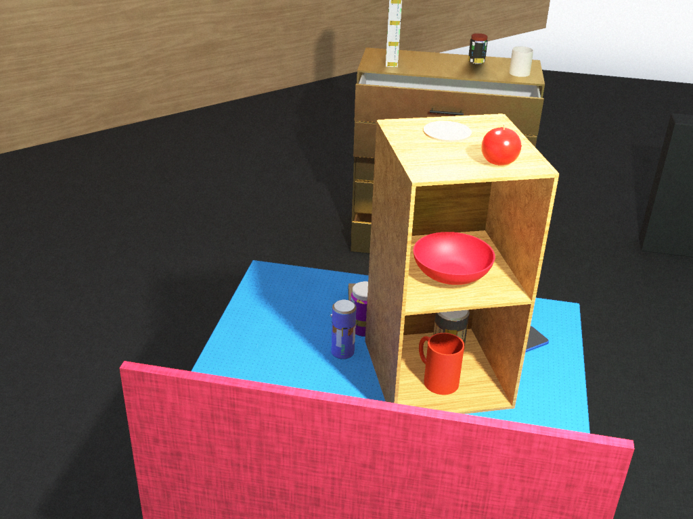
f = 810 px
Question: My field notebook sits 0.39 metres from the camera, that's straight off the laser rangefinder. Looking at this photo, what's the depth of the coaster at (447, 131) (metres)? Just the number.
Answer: 1.55

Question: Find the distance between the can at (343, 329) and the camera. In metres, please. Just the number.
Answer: 1.79

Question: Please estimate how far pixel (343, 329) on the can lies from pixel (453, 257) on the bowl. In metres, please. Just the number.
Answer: 0.3

